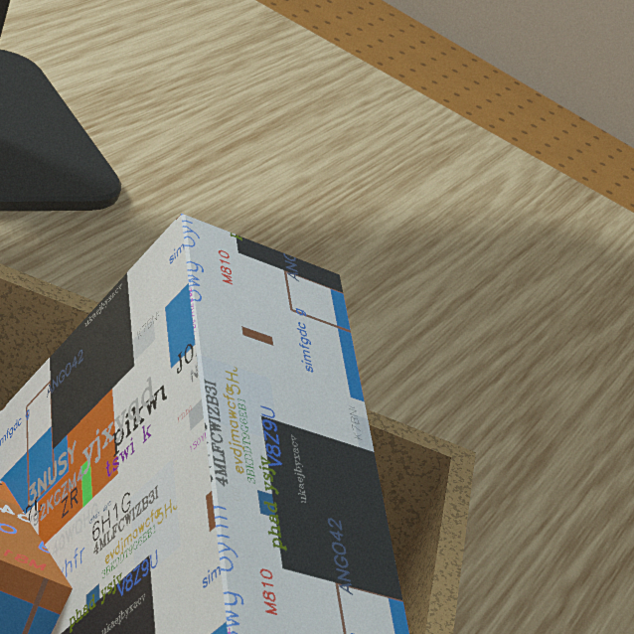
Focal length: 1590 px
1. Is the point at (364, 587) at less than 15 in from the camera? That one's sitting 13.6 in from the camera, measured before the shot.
yes
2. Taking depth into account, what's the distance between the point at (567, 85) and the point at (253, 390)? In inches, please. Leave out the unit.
95.2
